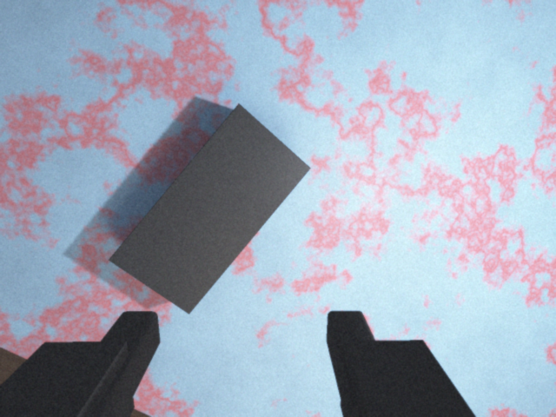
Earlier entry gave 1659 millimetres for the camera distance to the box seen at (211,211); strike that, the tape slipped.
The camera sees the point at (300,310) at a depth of 470 millimetres.
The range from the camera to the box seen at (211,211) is 369 millimetres.
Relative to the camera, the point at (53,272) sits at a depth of 401 millimetres.
